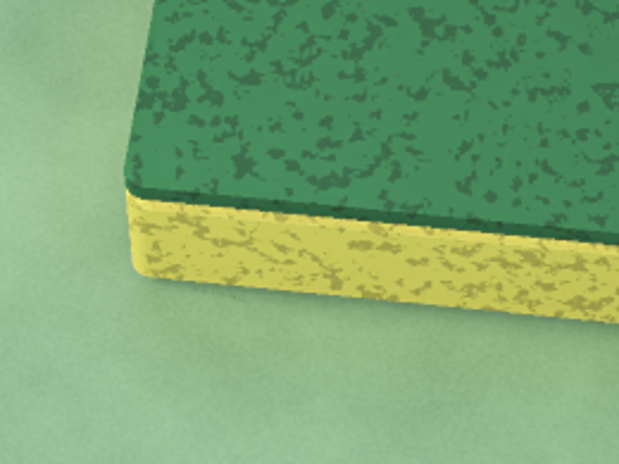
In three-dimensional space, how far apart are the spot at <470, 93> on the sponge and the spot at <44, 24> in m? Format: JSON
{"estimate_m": 0.093}
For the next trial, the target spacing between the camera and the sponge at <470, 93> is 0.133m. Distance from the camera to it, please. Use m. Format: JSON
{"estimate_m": 0.564}
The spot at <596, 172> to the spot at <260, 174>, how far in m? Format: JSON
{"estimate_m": 0.058}
